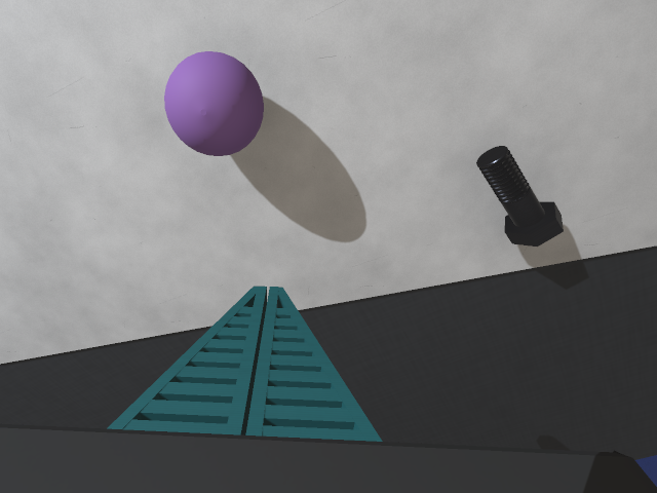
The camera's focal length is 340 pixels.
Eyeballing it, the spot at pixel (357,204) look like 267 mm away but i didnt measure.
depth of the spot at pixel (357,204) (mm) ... 261
